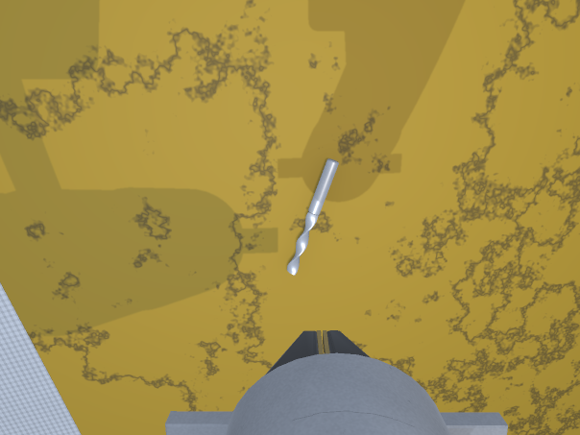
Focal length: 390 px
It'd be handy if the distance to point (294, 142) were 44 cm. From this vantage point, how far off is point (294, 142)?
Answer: 33.1 cm
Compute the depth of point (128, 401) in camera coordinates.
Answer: 40.7 cm
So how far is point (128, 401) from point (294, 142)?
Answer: 32.1 cm
